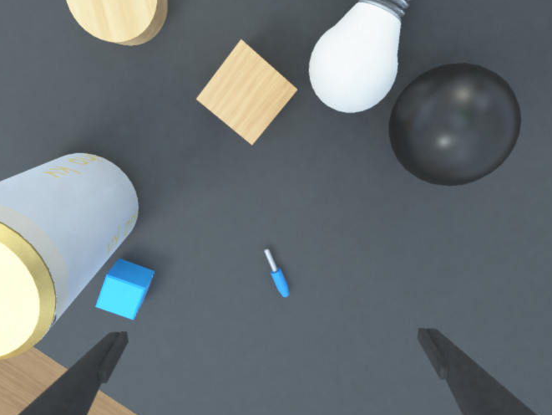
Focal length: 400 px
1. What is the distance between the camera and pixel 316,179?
About 26.7 cm.
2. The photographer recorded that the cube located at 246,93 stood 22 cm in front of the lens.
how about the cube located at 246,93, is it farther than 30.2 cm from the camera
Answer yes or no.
No.
